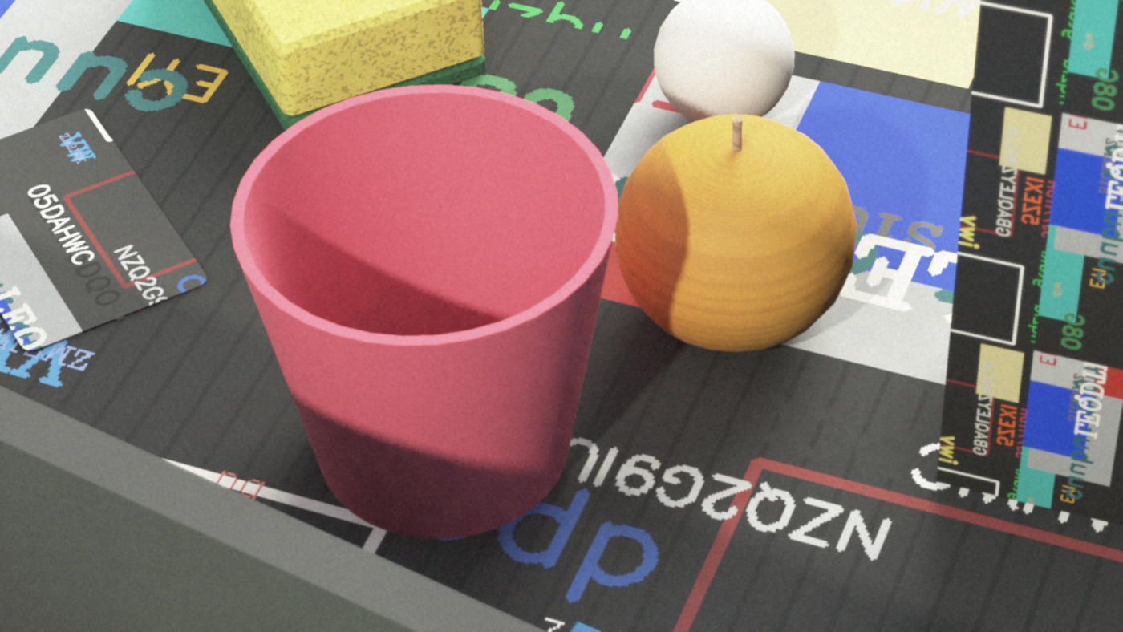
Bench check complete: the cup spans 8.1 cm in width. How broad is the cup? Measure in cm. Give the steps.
True span: about 8.1 cm, as given
No estimate is needed, so the answer is 8.1 cm.
